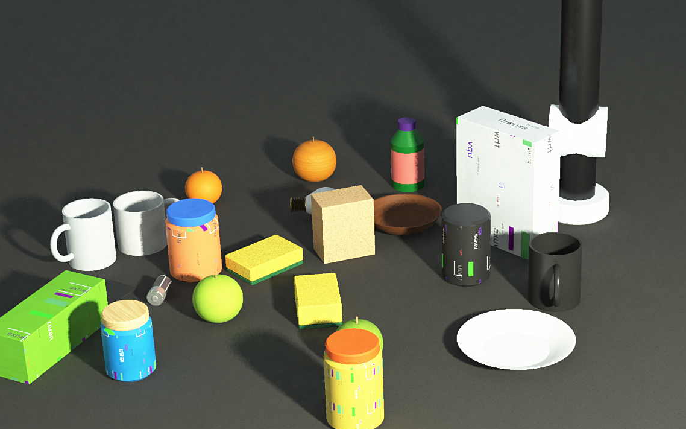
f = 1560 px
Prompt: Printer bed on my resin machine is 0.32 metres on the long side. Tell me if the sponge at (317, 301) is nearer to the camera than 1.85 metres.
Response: no

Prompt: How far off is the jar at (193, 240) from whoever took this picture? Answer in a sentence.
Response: In camera coordinates, the jar at (193, 240) has a depth of 2.39 metres.

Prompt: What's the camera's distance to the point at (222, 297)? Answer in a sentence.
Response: Along the camera's viewing axis, the point at (222, 297) is 2.28 metres out.

